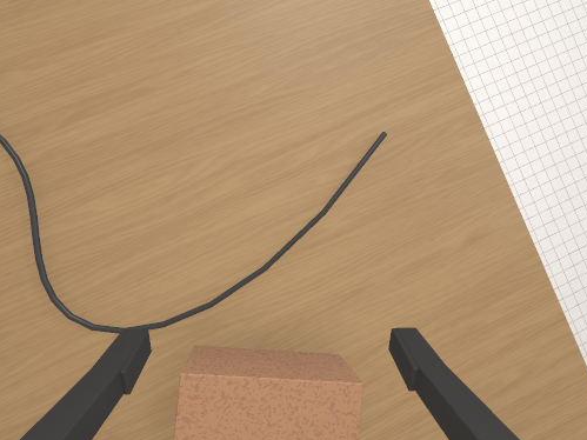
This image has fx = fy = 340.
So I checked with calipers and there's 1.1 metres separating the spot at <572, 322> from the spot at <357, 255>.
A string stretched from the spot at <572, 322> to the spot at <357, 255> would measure 1.1 metres.
